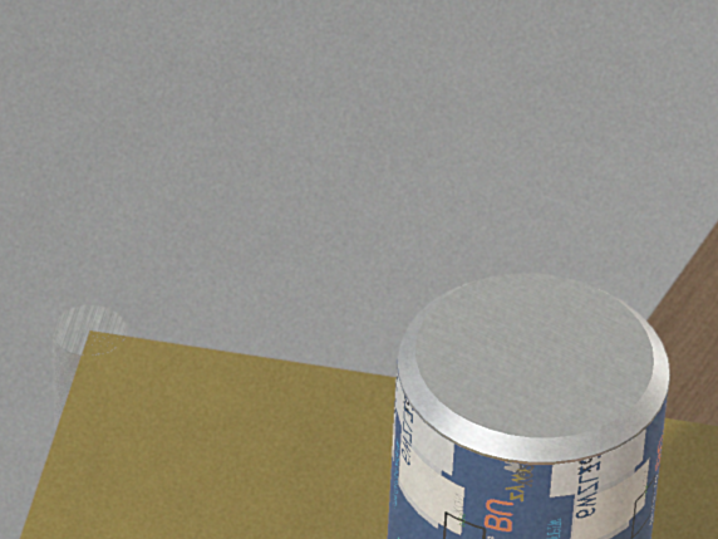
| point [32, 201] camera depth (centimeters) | 325.6 |
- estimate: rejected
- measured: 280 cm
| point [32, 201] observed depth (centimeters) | 280 |
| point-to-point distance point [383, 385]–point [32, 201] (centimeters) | 175.4 |
